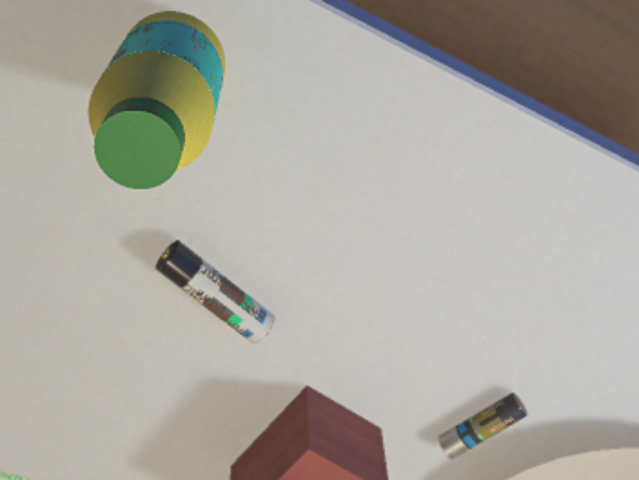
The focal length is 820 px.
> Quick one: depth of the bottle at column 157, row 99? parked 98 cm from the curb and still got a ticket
Roughly 28.6 cm from the viewpoint.
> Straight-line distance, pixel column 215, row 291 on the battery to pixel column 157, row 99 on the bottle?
They're about 14.2 cm apart.
